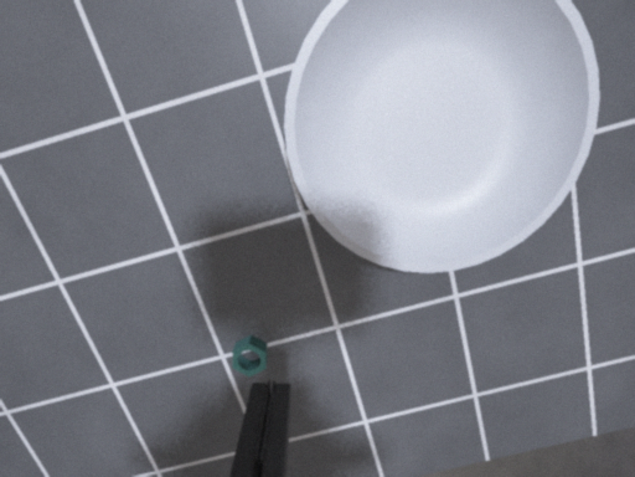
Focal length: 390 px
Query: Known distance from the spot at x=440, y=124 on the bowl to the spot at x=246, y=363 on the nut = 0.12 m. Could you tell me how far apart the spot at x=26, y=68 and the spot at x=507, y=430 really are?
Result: Around 0.24 m
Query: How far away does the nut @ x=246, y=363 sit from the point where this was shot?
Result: Around 0.164 m
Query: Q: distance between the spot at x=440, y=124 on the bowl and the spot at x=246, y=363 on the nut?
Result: 0.12 m
